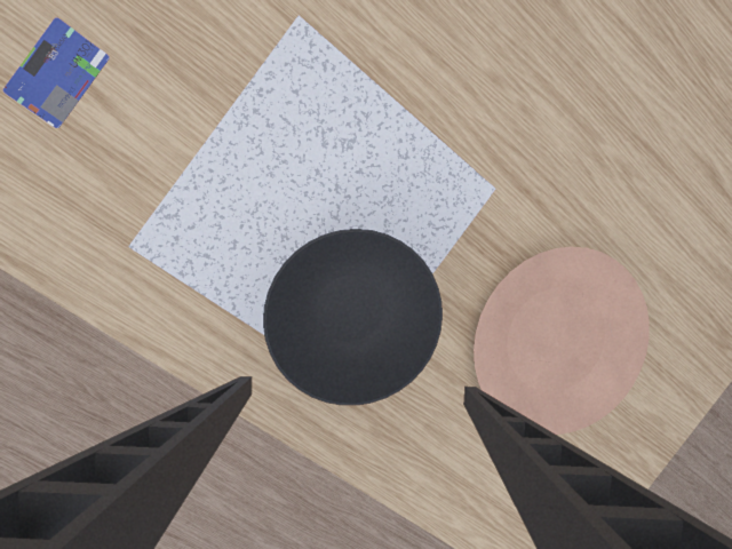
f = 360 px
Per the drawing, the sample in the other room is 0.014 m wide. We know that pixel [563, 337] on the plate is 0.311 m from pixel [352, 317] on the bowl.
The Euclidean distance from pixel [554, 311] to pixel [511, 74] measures 0.326 m.
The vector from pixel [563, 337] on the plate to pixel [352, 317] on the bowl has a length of 0.311 m.
